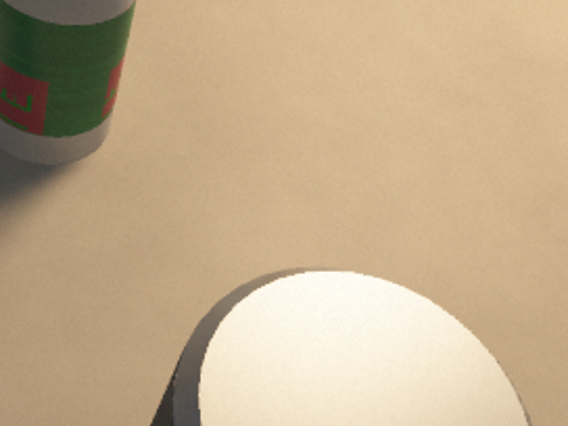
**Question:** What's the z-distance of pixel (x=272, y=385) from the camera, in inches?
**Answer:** 6.5

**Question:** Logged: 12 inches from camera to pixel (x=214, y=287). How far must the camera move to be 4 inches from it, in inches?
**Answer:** 8

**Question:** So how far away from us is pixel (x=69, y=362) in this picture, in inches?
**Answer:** 10.6

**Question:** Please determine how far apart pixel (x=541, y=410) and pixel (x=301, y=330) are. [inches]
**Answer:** 6.8

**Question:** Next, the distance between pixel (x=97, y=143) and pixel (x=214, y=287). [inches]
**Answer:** 2.8

